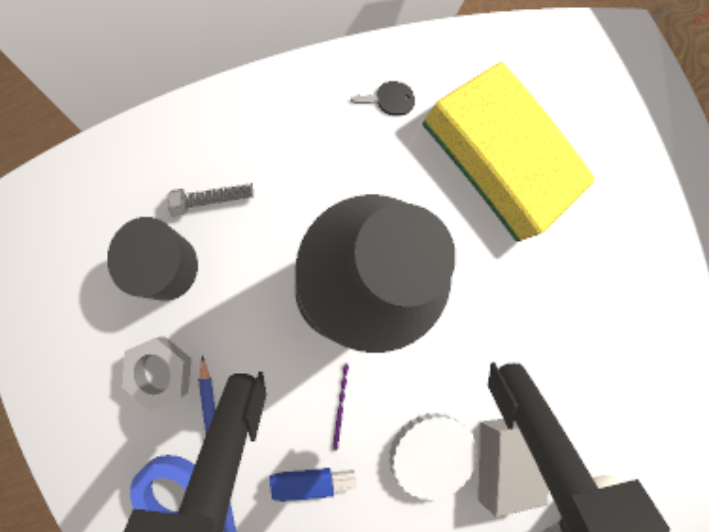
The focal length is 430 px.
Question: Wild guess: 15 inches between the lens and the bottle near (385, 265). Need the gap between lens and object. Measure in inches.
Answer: Approximately 4.7 inches

